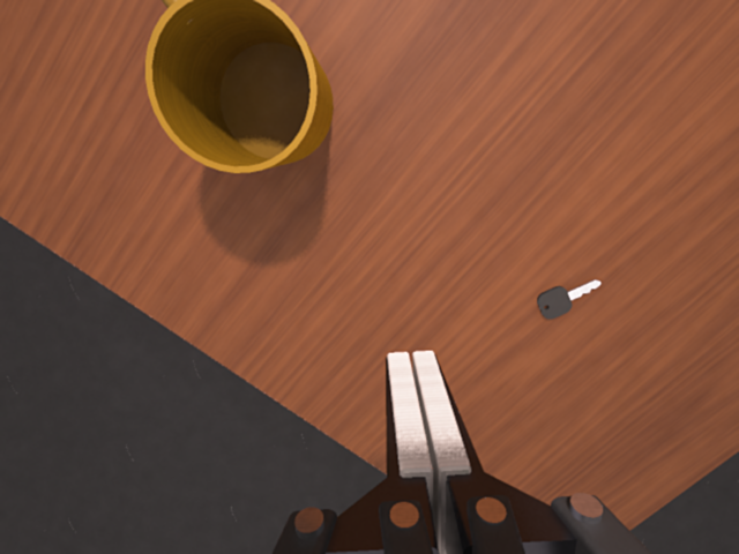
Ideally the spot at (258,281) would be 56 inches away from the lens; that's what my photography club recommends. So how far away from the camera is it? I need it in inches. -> 12.2 inches
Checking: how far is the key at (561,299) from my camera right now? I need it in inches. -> 12.3 inches
